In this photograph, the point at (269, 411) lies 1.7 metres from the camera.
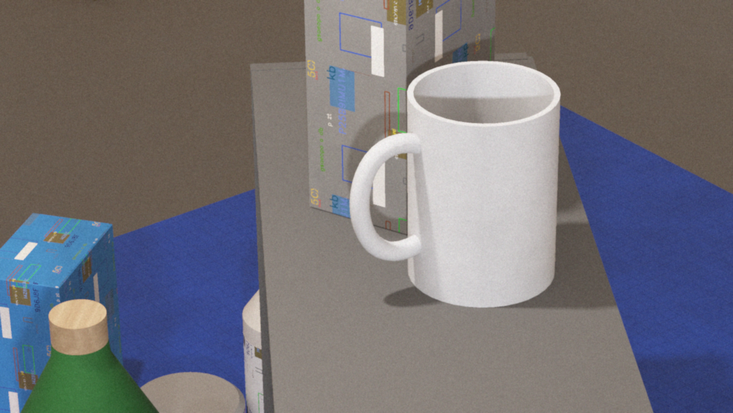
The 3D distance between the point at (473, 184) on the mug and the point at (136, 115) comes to 3.025 metres.
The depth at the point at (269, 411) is 1.7 metres.
